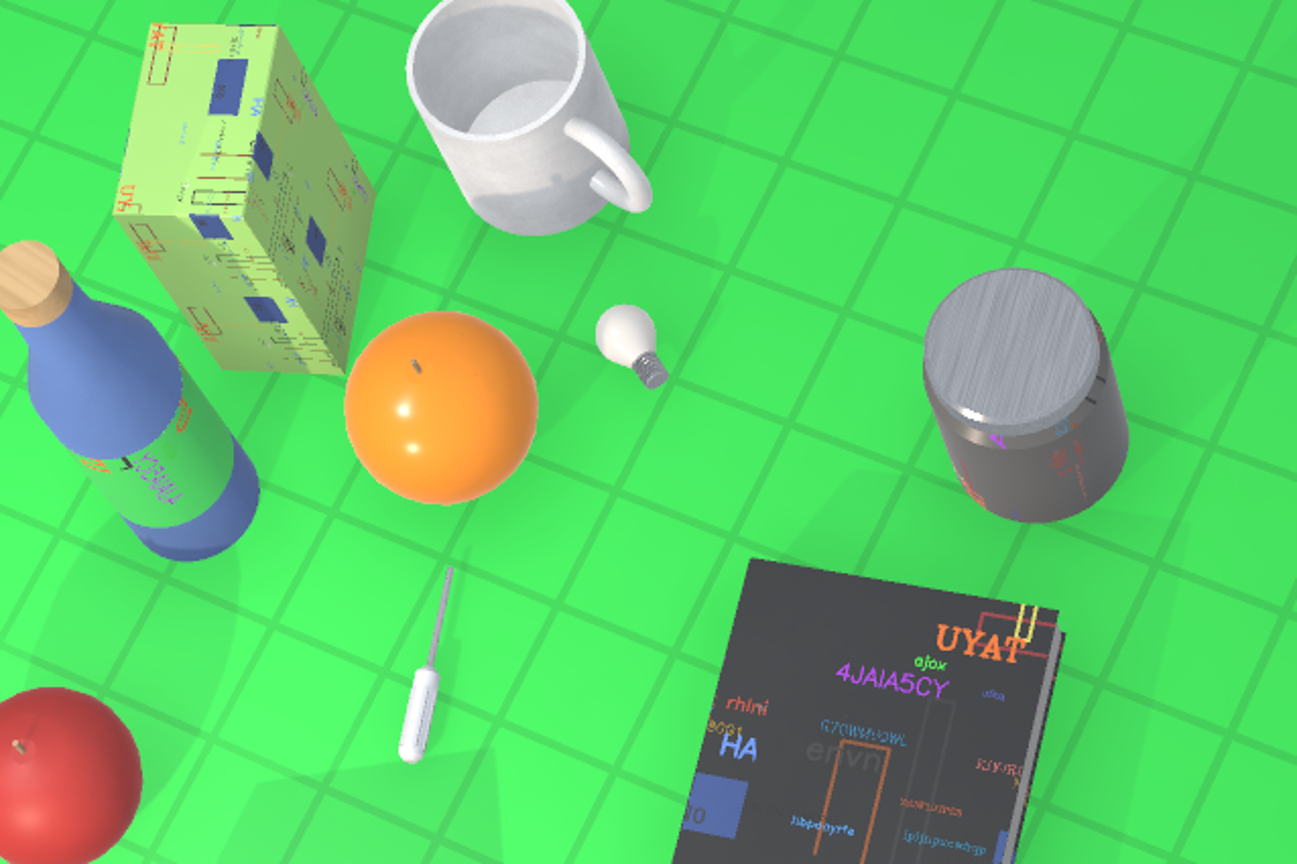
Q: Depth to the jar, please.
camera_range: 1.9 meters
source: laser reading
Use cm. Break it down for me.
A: Distance from the camera = 190.0 cm (as stated)
No estimate is needed, so the answer is 190.0 cm.
